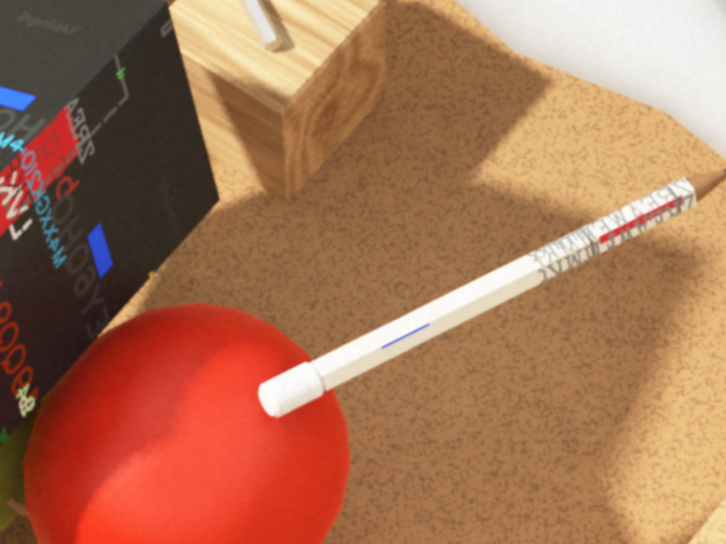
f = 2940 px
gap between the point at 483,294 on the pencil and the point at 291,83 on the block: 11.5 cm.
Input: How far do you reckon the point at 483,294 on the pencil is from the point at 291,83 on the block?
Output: 11.5 cm.
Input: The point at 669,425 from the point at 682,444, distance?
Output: About 0.7 cm.
